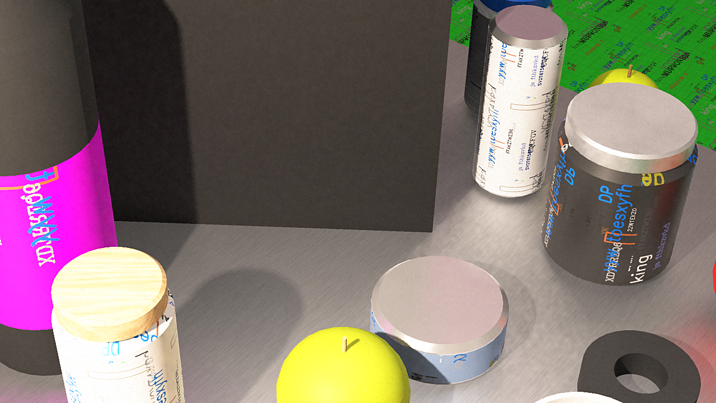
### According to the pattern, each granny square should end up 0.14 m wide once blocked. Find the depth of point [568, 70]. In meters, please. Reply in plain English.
Roughly 2.222 m from the viewpoint.

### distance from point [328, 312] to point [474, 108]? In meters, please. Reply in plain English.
Looks like 0.244 m.

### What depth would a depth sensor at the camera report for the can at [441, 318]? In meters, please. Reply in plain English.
0.699 m, roughly.

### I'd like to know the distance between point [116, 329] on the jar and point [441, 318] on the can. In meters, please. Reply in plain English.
Around 0.218 m, point to point.

